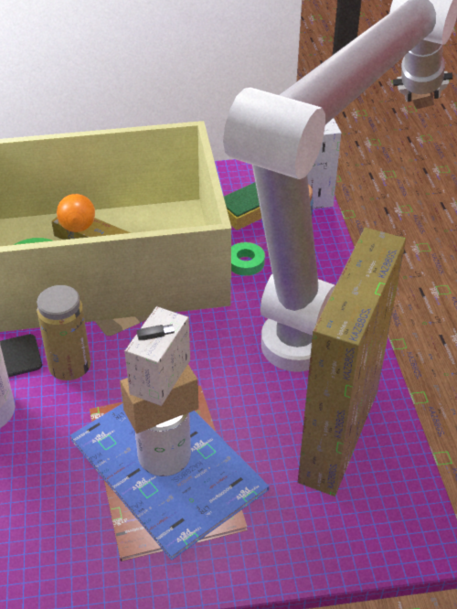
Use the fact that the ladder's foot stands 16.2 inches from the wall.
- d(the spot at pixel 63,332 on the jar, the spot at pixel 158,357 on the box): 11.5 inches
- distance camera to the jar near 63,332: 50.7 inches
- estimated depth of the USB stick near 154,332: 41.6 inches
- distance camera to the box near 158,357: 41 inches
